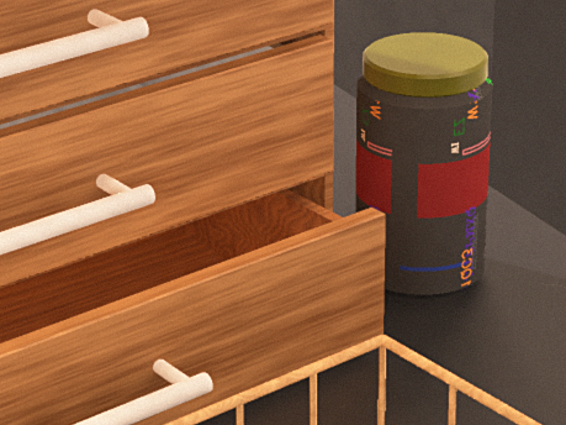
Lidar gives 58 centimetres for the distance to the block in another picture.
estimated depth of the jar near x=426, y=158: 113.7 centimetres.
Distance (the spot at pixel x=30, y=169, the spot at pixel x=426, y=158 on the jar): 27.5 centimetres.
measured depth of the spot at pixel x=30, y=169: 97.1 centimetres.
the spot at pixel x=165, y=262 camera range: 121.1 centimetres.
